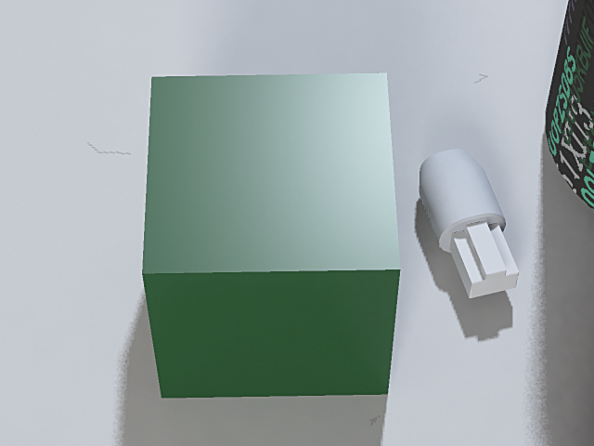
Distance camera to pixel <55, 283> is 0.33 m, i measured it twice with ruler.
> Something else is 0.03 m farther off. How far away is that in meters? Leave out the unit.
0.36
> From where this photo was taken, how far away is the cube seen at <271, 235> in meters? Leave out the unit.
0.28
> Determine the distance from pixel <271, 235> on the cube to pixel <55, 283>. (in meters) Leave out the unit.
0.07
